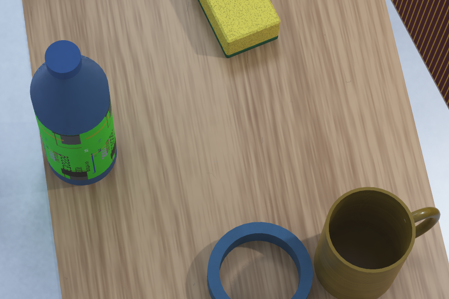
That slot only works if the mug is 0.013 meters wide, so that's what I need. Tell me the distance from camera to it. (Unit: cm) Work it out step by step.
Physical span ≈ 8.0 cm
Edges: (328, 211), (402, 265)
Span in the image = √((402 − 328)² + (265 − 211)²) = 92 px
Focal length ≈ 1290 px
Distance from the camera = focal length × physical span / span in the image = 1290 × 8.0 / 92 = 112.2 cm
